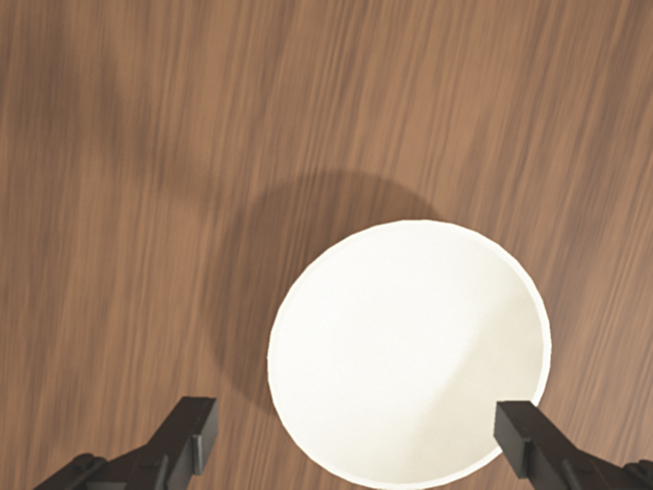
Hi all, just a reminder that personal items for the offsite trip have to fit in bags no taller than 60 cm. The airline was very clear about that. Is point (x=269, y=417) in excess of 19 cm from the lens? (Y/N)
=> Y
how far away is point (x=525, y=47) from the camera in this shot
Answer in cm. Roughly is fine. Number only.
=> 20
